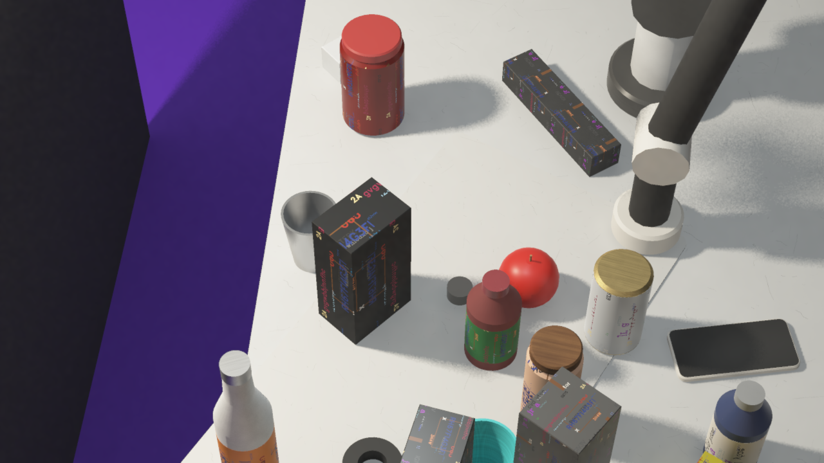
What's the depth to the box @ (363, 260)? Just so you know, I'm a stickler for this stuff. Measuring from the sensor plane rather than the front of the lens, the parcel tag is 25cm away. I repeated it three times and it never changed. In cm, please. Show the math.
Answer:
Actual size ≈ 11.0 cm
Endpoints: (314, 264), (411, 257)
Apparent size = √((411 − 314)² + (264 − 257)²) = 97 px
Focal length ≈ 1530 px
Depth = focal length × actual size ÷ apparent size = 1530 × 11.0 ÷ 97 = 173.5 cm
